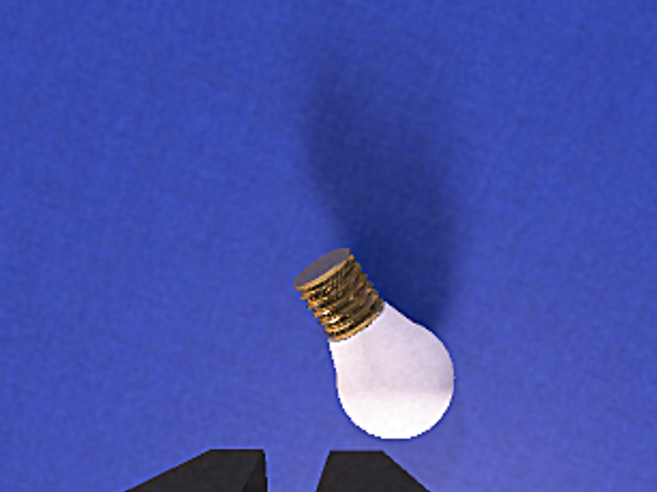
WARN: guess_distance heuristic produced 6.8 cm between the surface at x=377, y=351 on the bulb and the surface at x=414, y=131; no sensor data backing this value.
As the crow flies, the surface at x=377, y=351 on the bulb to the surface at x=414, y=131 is 5.5 cm.
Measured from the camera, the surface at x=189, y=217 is 25.3 cm away.
